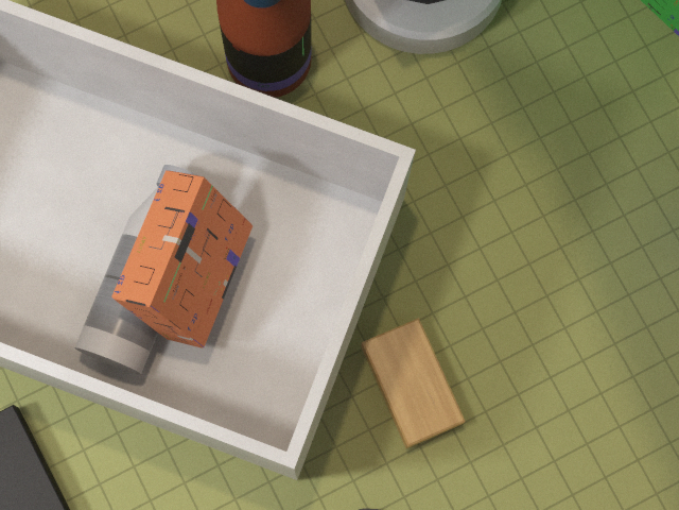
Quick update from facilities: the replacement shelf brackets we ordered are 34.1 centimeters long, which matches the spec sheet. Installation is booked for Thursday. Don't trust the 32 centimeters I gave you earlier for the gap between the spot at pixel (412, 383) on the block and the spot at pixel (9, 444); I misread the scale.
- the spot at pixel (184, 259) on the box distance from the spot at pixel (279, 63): 14.4 centimeters
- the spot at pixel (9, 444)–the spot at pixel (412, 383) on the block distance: 25.9 centimeters
